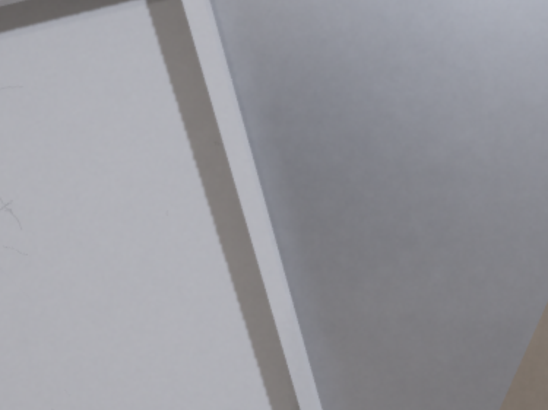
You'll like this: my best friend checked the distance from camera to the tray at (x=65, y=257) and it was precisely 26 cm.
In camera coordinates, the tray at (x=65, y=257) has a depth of 26 cm.
